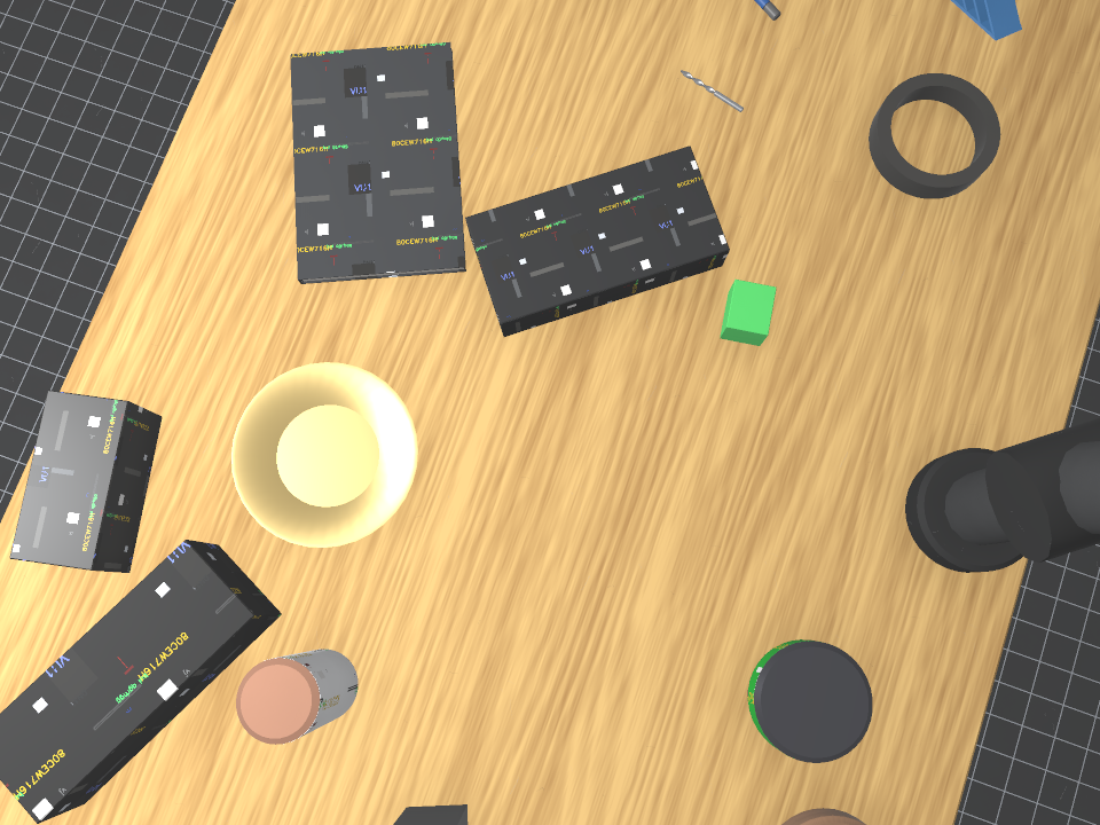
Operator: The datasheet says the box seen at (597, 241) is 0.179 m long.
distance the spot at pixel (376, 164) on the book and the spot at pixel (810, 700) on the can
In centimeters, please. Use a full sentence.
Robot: In the real scene, the spot at pixel (376, 164) on the book and the spot at pixel (810, 700) on the can are separated by 51.3 cm, point to point.
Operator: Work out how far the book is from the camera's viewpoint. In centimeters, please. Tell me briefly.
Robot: The book sits 81.8 cm from the camera.
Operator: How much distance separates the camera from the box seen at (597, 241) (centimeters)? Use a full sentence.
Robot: Measured from the camera, the box seen at (597, 241) is 77.5 cm away.
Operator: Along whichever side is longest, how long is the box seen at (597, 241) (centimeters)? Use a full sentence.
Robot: Along its longest axis, the box seen at (597, 241) measures 17.9 cm.
